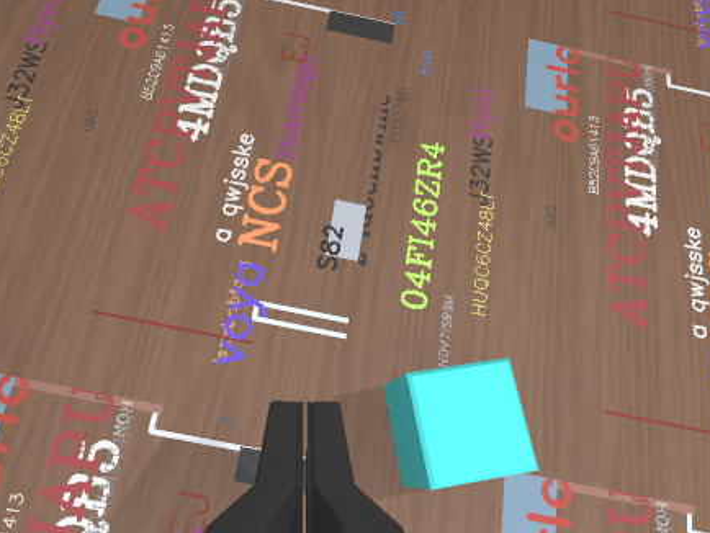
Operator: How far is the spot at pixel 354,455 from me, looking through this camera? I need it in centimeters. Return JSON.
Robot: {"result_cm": 19.1}
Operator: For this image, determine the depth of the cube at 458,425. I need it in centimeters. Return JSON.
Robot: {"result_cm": 16.8}
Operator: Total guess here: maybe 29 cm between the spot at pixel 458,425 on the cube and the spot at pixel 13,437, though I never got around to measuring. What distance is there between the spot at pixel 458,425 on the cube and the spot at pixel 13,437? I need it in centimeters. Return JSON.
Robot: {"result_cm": 13.5}
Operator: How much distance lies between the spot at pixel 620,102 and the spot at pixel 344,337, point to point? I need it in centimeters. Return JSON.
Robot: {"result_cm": 16}
